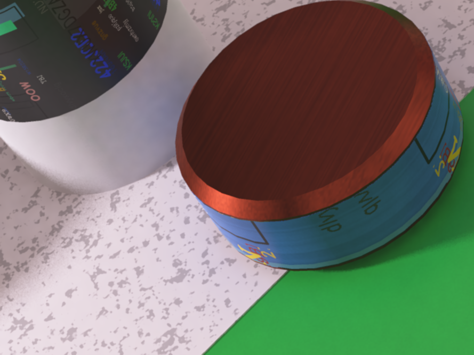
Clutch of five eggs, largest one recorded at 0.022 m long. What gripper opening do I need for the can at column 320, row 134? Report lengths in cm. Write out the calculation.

Distance ~ 55.3 cm
Endpoints: (206, 211), (436, 58)
Apparent span = sqrt((436 - 206)**2 + (211 - 58)**2) = 276 px
Focal length ~ 1850 px
Real span = distance * apparent span / focal length = 55.3 * 276 / 1850 = 8.3 cm
